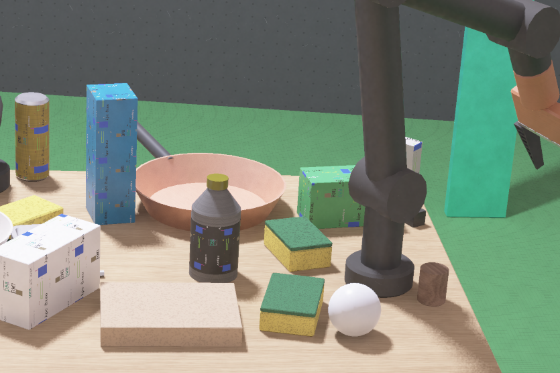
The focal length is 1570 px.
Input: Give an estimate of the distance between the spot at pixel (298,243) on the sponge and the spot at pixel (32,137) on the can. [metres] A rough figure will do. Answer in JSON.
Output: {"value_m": 0.5}
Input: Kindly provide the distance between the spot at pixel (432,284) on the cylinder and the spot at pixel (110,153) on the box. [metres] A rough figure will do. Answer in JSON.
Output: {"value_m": 0.5}
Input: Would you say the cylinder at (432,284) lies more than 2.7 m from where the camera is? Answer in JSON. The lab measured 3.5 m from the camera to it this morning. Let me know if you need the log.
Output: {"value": true}
